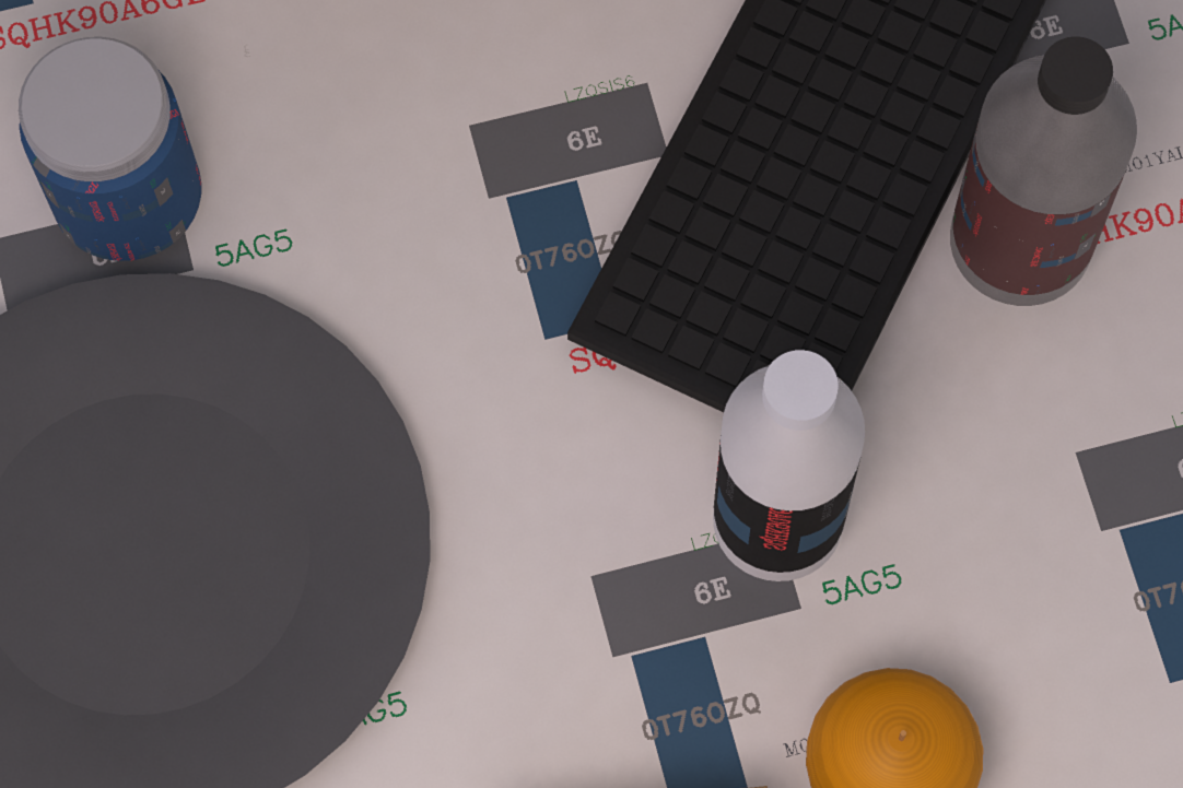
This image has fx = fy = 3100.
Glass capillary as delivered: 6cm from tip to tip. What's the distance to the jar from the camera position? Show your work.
Actual span ≈ 6.9 cm
Opposite edges: (35, 173), (183, 124)
Span in the image = √((183 − 35)² + (173 − 124)²) = 156 px
Distance from the camera = focal length × actual span / span in the image = 3100 × 6.9 / 156 = 137.1 cm
